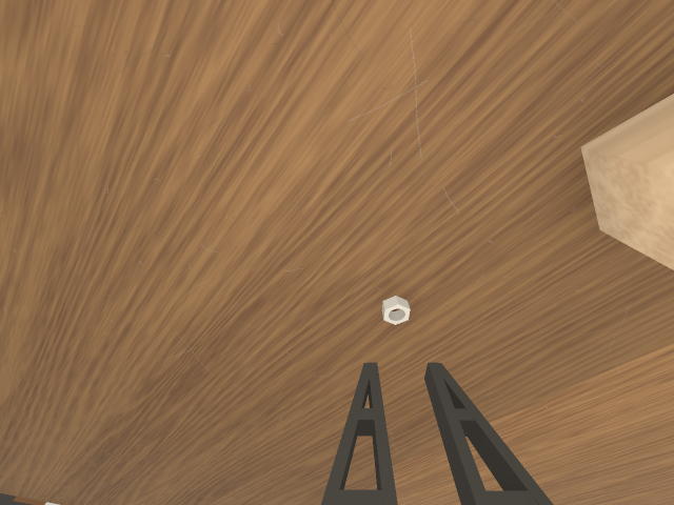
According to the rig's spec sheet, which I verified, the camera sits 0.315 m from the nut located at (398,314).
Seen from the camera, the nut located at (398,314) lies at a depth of 0.315 m.
